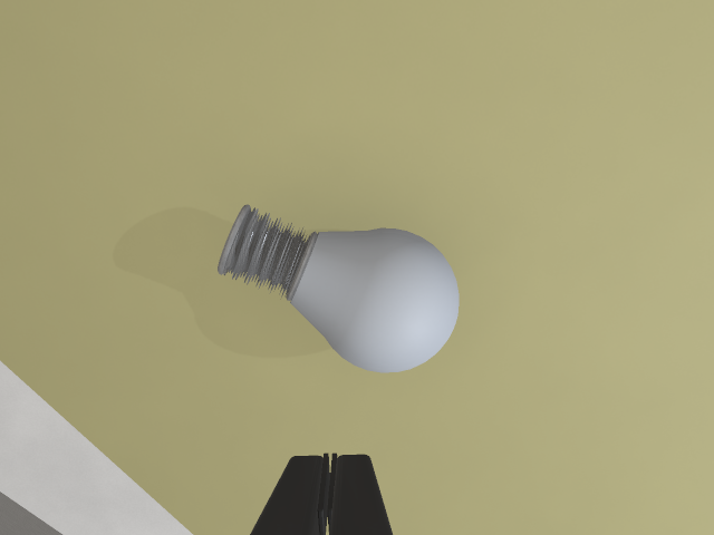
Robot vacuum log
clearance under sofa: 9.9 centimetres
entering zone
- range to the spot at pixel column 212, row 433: 25 centimetres
